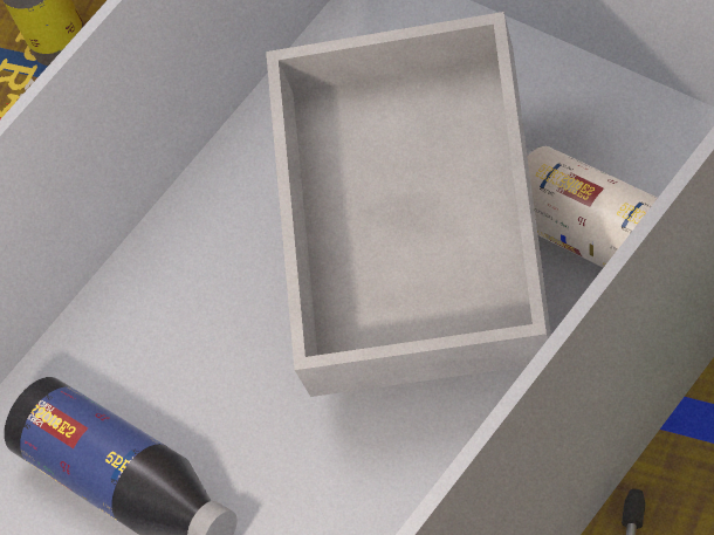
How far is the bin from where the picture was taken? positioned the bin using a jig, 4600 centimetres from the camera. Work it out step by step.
4600 centimetres can't be right, so I'll go by the picture.
Physical size ≈ 21.9 cm
Opposite edges: (380, 33), (426, 380)
Apparent size = √((426 − 380)² + (380 − 33)²) = 350 px
Focal length ≈ 2420 px
Distance = focal length × physical size ÷ apparent size = 2420 × 21.9 ÷ 350 = 151.4 cm
